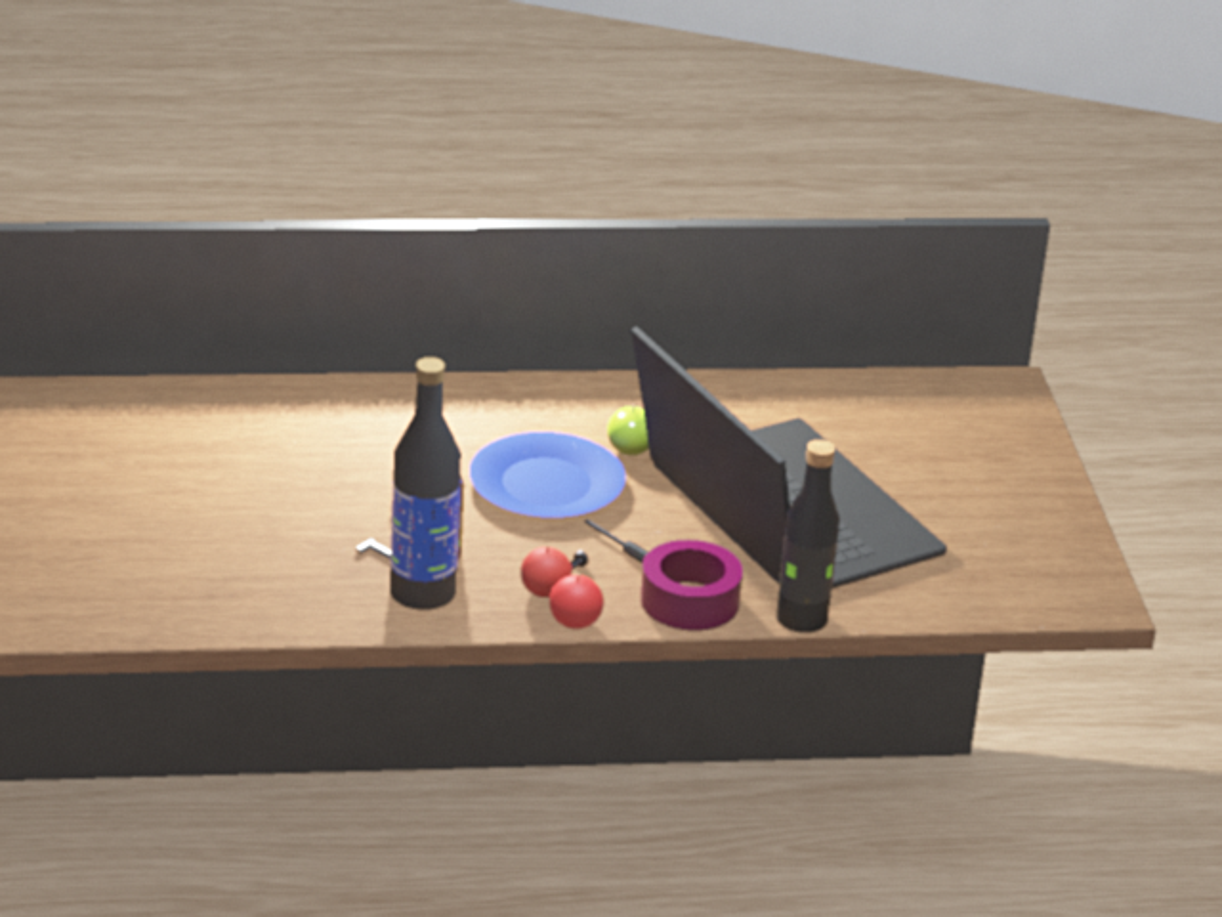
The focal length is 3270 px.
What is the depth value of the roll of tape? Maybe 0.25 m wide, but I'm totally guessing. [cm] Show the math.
Physical size ≈ 11.0 cm
Edges: (642, 584), (739, 584)
Size in pixels = 739 − 642 = 97 px
Depth = focal length × physical size ÷ size in pixels = 3270 × 11.0 ÷ 97 = 370.8 cm
